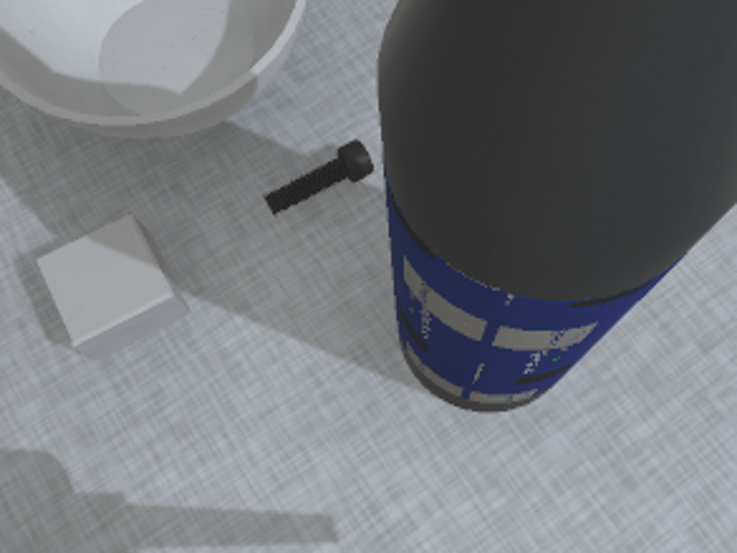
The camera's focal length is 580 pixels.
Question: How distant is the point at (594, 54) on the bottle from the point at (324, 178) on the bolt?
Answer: 14.8cm

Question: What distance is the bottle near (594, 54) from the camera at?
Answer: 6.1cm

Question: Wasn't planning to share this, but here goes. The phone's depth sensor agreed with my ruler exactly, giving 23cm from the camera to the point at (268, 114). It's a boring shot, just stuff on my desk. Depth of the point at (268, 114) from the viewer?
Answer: 23cm

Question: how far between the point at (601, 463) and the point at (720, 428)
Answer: 4cm

